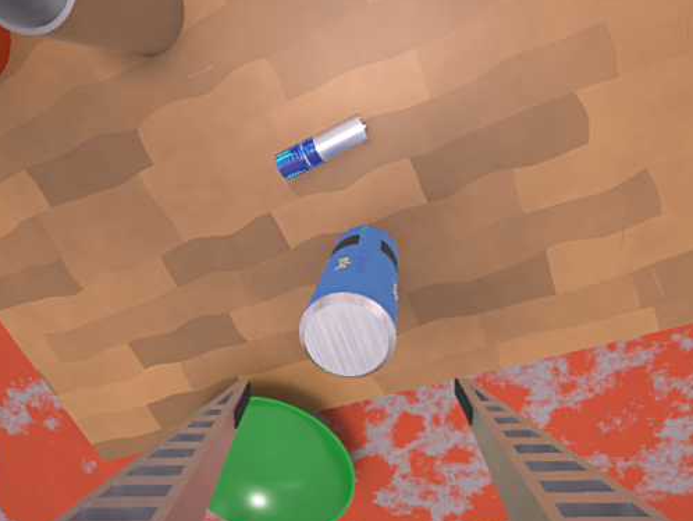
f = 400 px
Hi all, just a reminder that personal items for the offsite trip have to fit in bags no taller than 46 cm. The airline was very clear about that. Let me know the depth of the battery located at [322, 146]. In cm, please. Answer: 29
